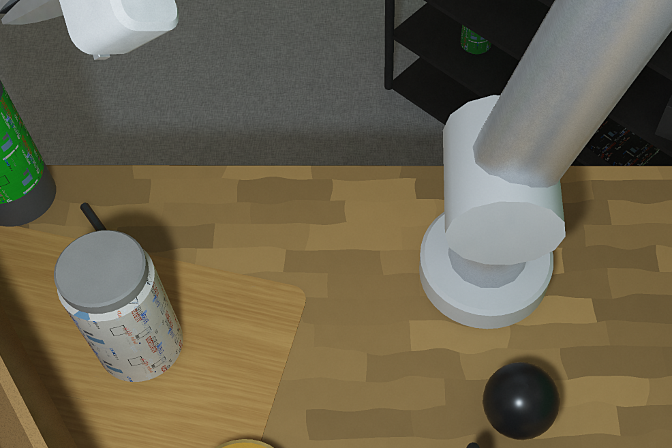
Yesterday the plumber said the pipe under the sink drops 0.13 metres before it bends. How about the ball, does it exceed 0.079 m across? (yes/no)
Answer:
no
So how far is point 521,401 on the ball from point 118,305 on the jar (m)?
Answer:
~0.331 m
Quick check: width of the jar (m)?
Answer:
~0.073 m
